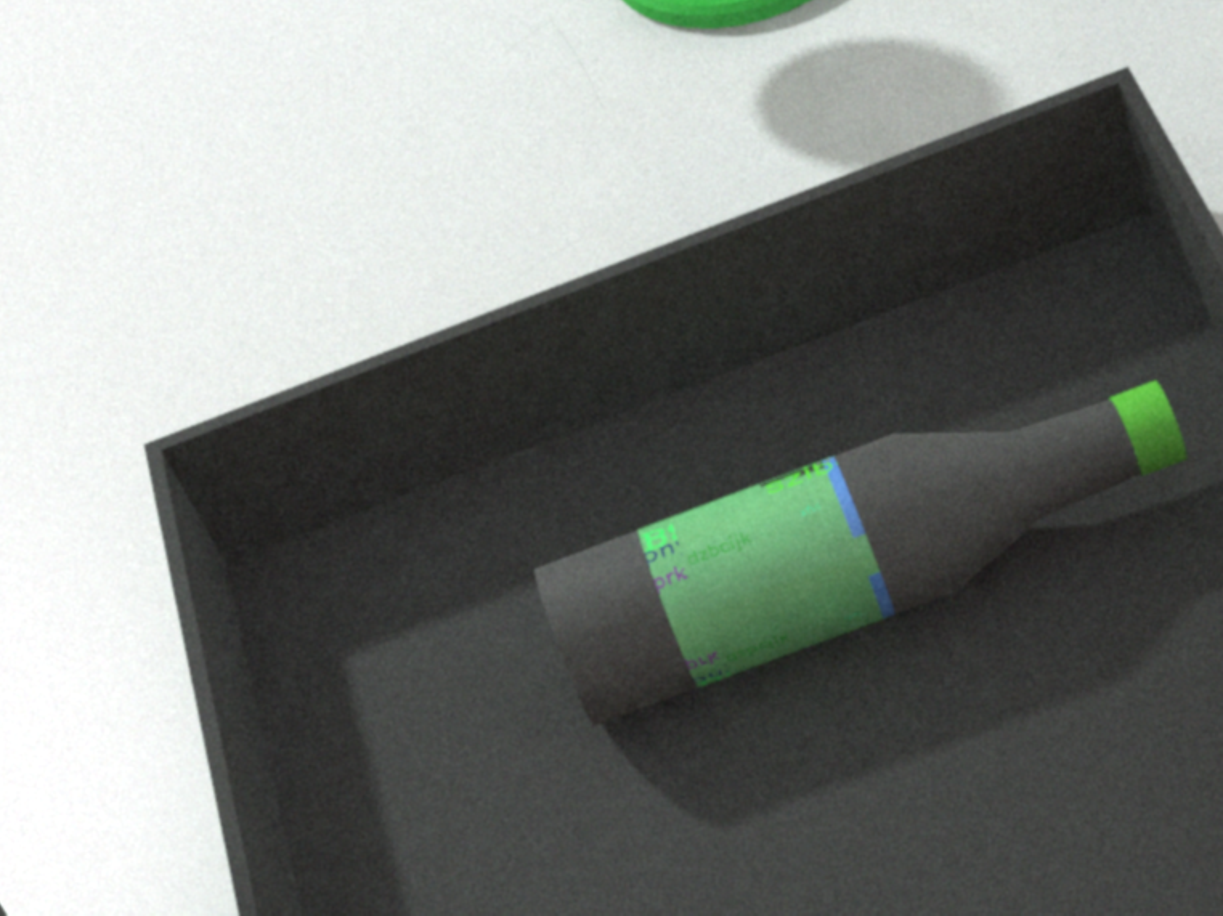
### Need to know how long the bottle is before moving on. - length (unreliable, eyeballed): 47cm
Approx. 23cm.

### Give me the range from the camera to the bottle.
Approx. 124cm.

